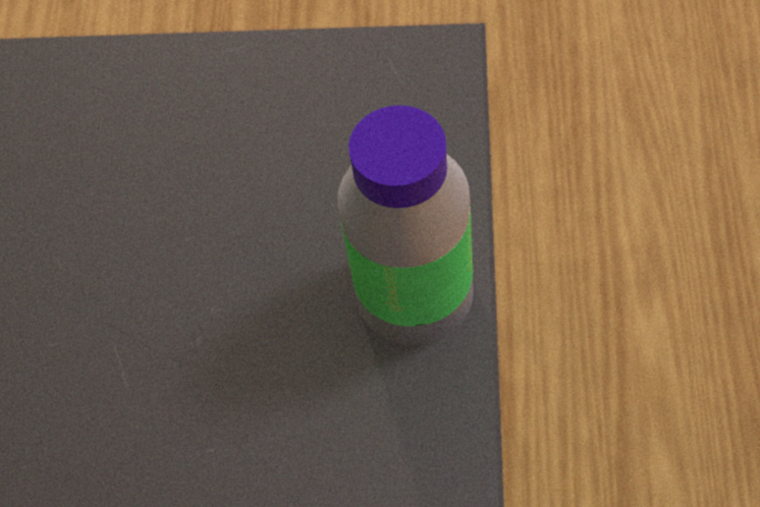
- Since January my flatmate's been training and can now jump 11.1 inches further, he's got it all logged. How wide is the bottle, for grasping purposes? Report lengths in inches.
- ~1.6 inches
